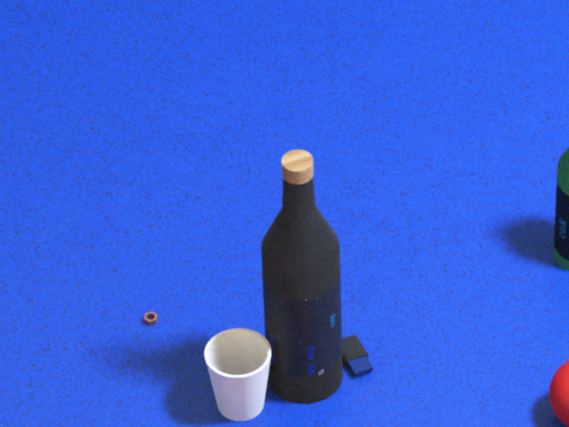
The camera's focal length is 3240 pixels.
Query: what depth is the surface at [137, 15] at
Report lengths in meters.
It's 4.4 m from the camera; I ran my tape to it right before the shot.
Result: 4.4
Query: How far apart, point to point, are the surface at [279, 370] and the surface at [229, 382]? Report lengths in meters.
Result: 0.08
